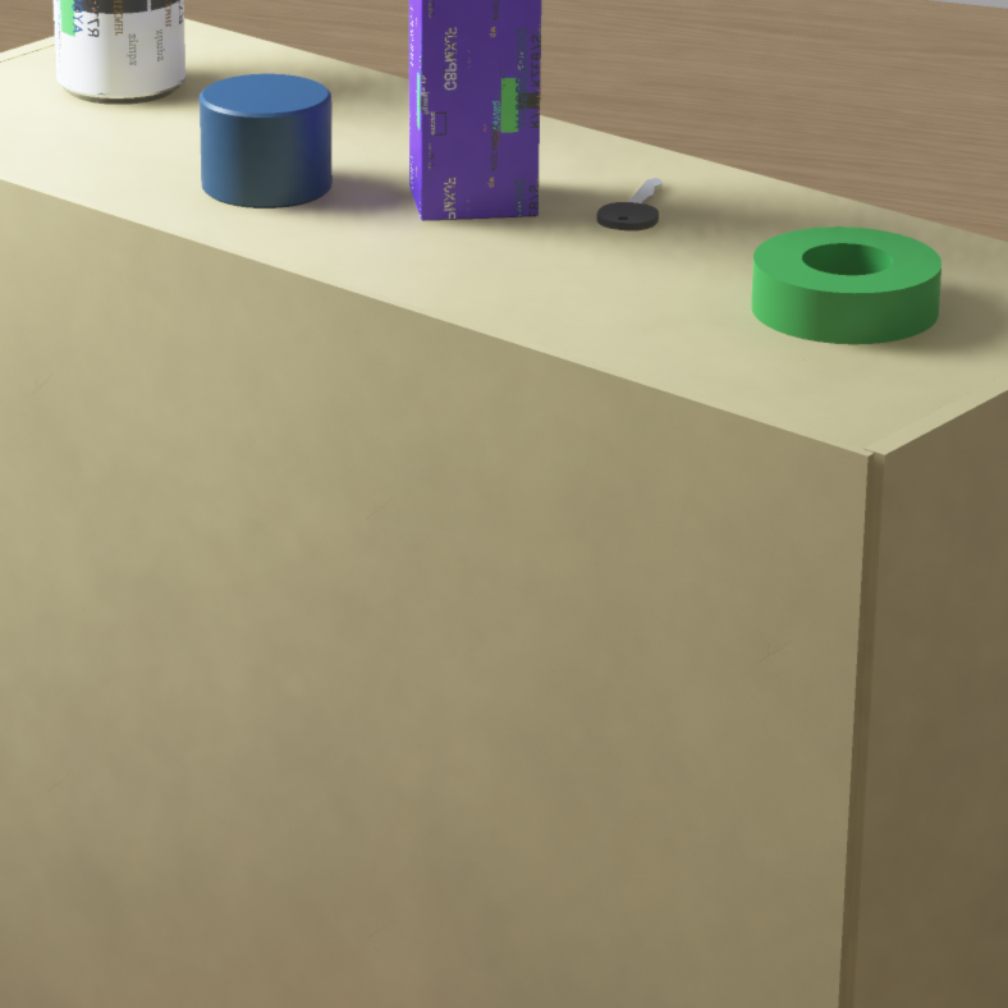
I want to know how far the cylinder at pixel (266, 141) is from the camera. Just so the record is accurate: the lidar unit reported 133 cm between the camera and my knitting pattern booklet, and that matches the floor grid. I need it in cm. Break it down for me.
Real span ≈ 4.9 cm
Edges: (201, 141), (331, 141)
Span in pixels = 331 - 201 = 130 px
Focal length ≈ 3830 px
Distance from the camera = focal length * real span / span in pixels = 3830 * 4.9 / 130 = 144.4 cm
